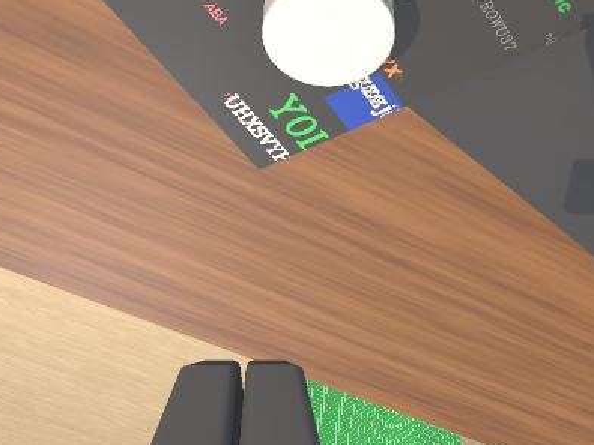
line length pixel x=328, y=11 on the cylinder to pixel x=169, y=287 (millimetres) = 229
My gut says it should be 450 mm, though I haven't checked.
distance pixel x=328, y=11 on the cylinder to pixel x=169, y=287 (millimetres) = 229
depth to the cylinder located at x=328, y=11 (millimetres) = 317
